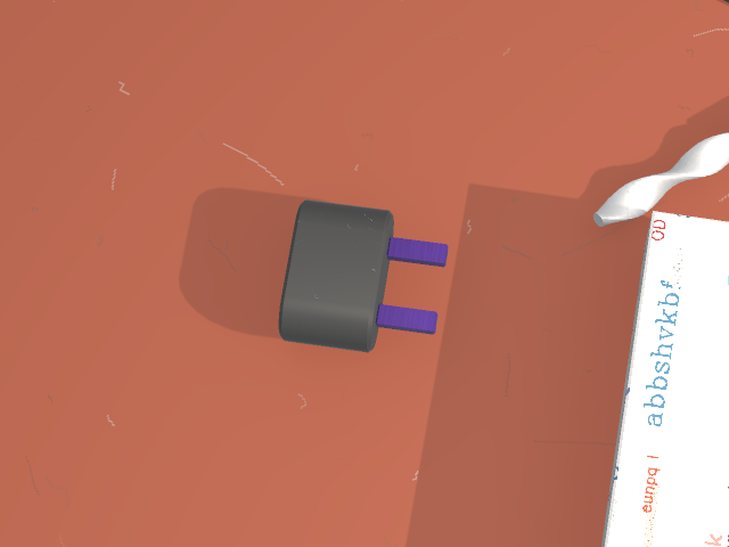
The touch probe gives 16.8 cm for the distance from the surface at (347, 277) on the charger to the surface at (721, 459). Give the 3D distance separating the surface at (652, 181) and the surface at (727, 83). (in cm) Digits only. 6.3
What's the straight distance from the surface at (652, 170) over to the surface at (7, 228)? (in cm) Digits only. 28.2
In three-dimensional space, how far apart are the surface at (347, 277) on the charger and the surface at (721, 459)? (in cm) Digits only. 16.8
